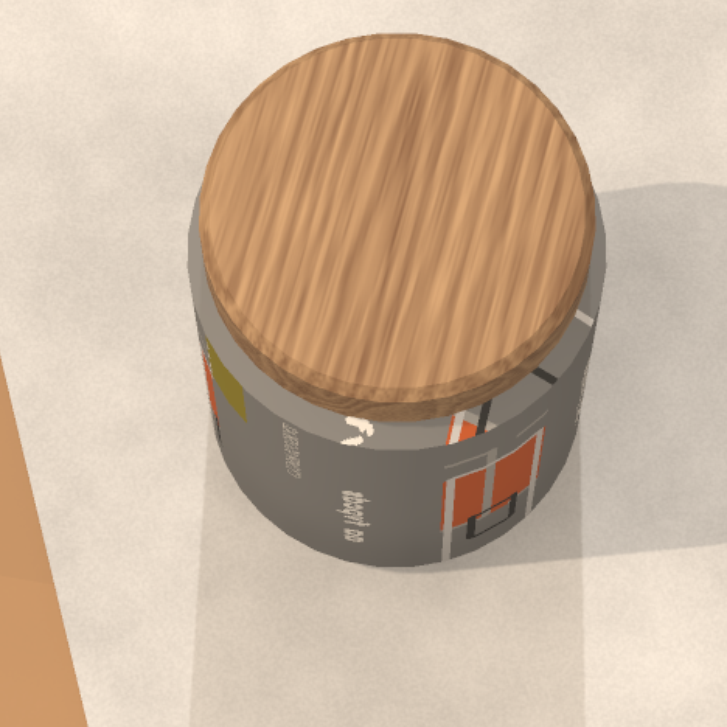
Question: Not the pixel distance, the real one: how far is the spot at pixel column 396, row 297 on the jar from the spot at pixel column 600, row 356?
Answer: about 11.6cm

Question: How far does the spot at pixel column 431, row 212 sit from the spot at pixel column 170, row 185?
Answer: about 12.7cm

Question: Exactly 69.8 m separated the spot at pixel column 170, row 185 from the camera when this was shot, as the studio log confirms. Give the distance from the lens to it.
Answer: Roughly 69.8cm. The 69.8 m figure must have the wrong number or unit.

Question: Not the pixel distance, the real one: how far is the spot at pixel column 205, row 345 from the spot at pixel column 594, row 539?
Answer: about 10.9cm

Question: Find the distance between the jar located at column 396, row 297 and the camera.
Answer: about 57.8cm

